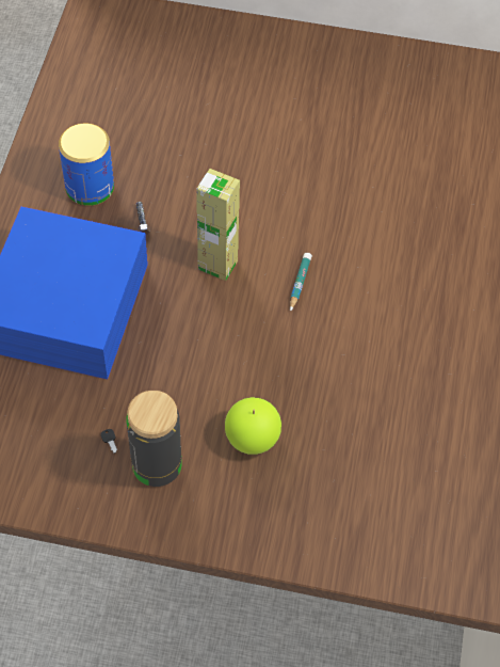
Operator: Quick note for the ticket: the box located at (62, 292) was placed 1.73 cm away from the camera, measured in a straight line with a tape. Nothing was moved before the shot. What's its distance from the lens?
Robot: It looks closer to 1.73 m, so I'd double-check that 1.73 cm.
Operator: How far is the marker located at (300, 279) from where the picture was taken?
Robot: about 1.84 m
